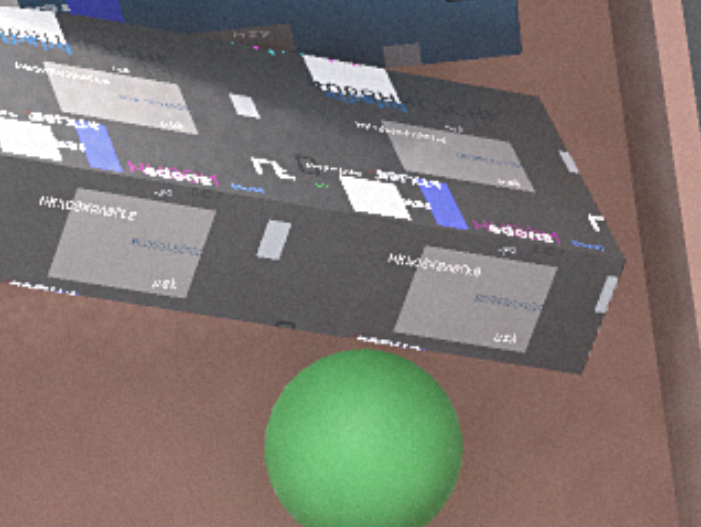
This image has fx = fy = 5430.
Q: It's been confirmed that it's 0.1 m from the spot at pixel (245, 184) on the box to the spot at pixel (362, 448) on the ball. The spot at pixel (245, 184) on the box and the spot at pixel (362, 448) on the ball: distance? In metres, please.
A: The stated value is 0.1 m.
